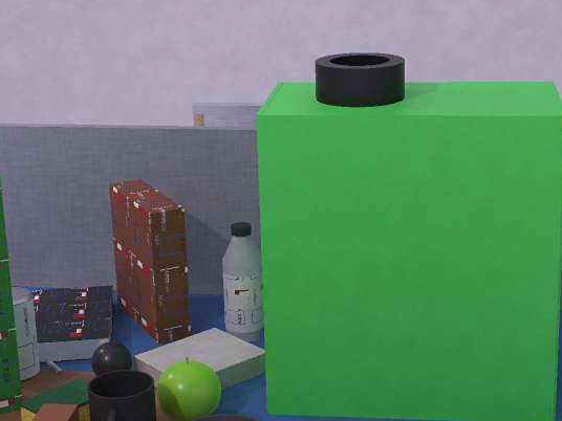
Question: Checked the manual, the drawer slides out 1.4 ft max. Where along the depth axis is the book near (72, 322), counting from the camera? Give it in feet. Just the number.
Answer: 5.9

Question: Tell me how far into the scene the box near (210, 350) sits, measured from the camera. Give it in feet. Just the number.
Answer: 5.5

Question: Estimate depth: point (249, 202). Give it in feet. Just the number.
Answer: 6.5

